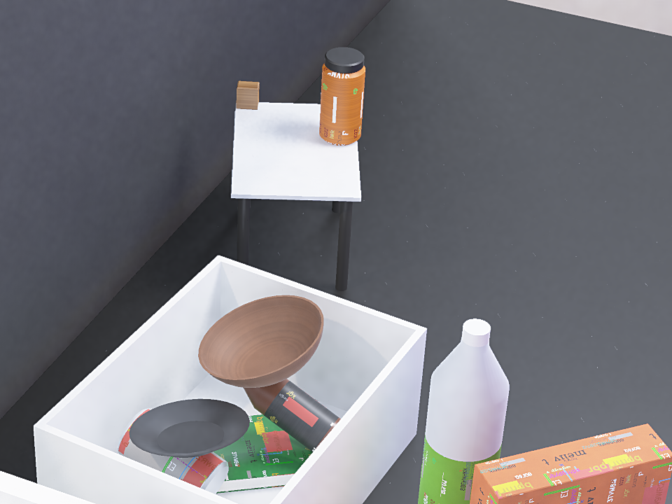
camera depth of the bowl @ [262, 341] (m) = 2.08
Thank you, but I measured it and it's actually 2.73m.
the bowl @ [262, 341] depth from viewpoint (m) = 2.73
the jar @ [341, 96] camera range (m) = 3.09
